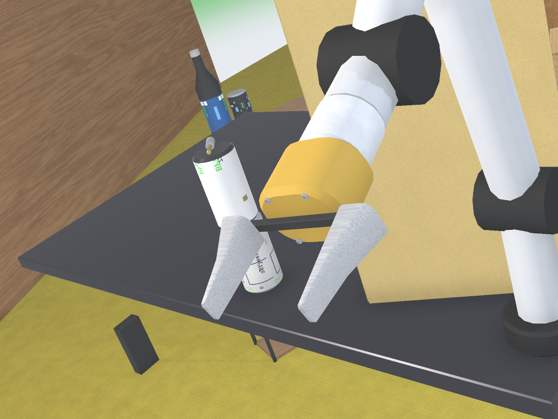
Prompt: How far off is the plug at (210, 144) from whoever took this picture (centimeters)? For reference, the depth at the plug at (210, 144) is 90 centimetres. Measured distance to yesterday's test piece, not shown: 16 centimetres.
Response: 90 centimetres

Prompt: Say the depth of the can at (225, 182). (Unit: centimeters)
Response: 89 centimetres

